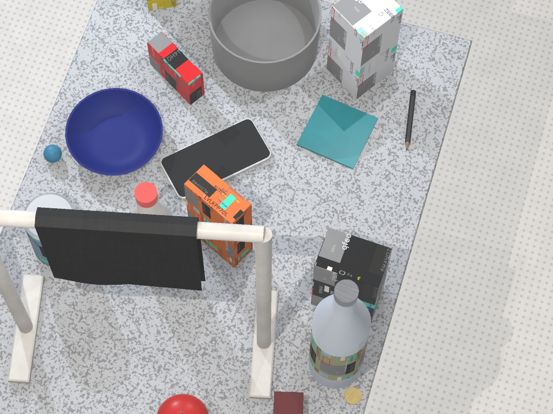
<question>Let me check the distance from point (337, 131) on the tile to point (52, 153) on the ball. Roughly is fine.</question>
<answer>about 0.4m</answer>
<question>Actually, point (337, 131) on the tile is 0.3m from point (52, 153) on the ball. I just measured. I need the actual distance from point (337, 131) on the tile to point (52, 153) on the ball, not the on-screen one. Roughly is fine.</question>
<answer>0.3m</answer>
